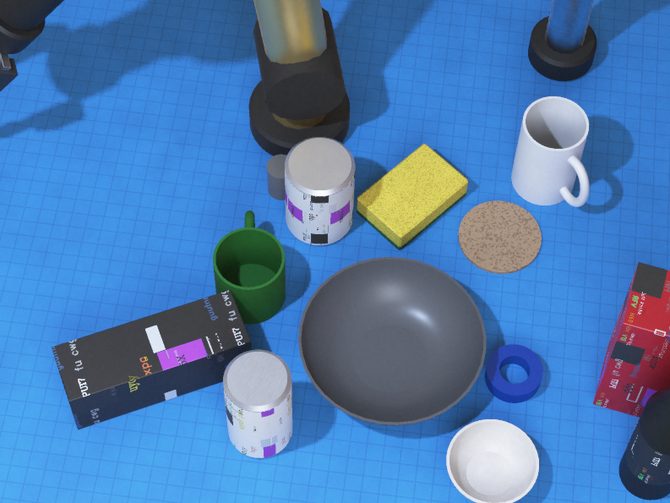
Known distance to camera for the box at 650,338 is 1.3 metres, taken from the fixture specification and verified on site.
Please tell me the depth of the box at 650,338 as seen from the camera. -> 1.3 metres.
